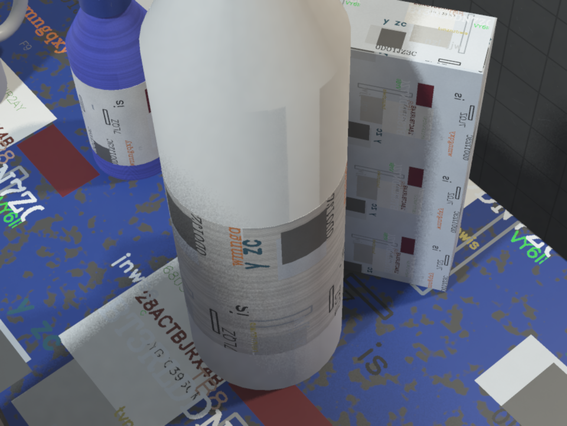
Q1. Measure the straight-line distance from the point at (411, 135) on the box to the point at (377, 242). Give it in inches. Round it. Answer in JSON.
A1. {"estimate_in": 4}

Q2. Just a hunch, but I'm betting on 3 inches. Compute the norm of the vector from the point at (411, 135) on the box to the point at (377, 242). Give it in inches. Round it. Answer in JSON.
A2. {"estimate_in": 4}

